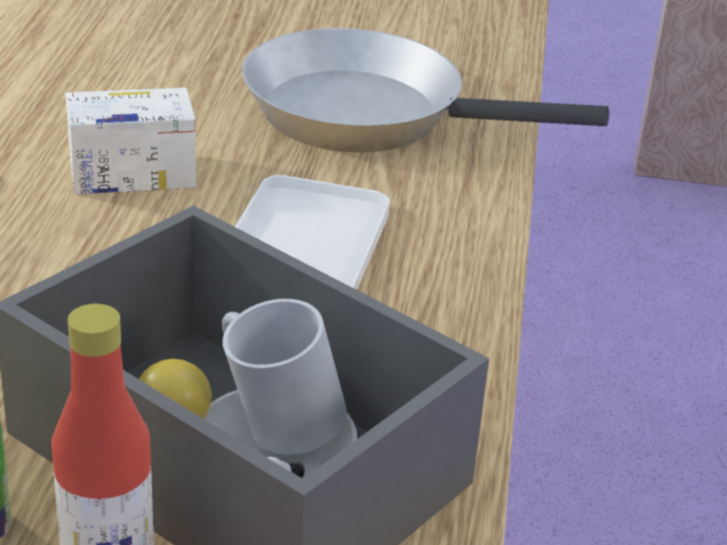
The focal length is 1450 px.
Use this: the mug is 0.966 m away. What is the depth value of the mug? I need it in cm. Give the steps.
Depth = 96.6 cm, as given
Answer: 96.6 cm
